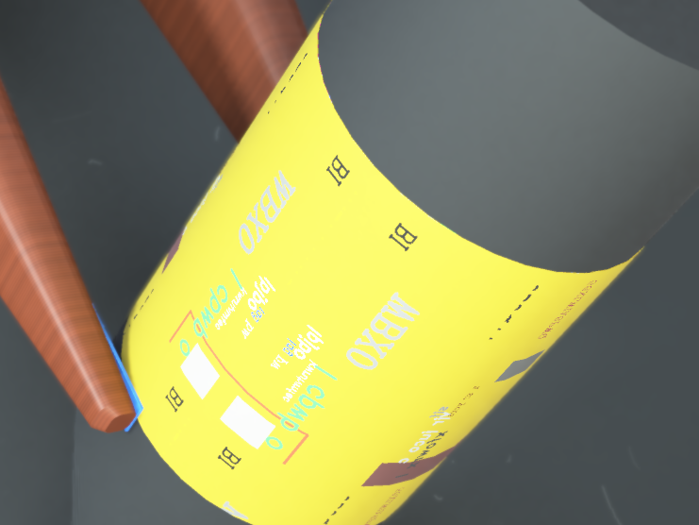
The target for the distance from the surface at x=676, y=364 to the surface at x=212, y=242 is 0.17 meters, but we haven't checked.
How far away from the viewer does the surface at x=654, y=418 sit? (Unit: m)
0.432 meters

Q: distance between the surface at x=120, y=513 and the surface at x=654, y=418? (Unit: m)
0.191 meters

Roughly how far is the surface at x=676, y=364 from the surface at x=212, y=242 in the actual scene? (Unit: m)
0.216 meters

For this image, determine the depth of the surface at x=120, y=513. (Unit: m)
0.285 meters

